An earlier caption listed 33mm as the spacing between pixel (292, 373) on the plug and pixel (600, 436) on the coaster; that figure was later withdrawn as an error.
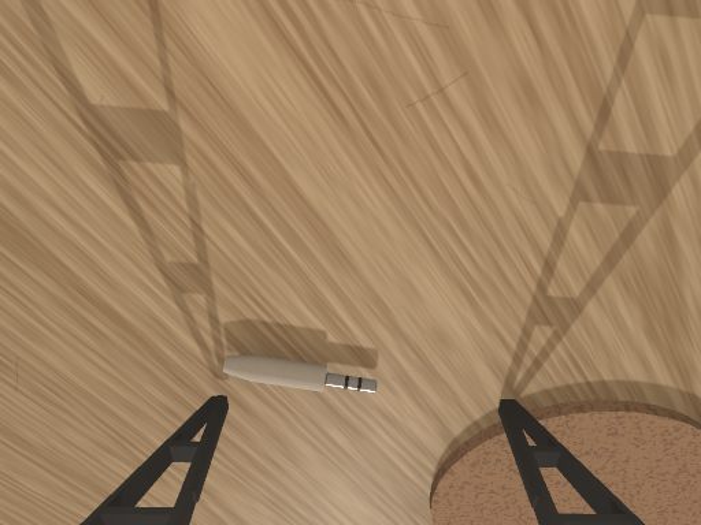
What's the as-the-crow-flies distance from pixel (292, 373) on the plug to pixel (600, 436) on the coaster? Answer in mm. 88mm.
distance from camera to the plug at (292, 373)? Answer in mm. 114mm.
